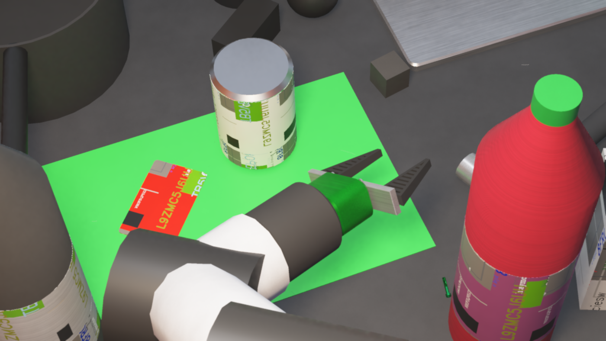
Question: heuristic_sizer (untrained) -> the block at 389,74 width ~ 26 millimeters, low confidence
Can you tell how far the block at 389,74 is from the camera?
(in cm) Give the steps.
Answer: Physical size ≈ 4.0 cm
Endpoints: (372, 83), (407, 65)
Size in pixels = sqrt((407 - 372)^2 + (83 - 65)^2) = 39 px
Focal length ≈ 1110 px
Distance = focal length * physical size / size in pixels = 1110 * 4.0 / 39 = 113.8 cm
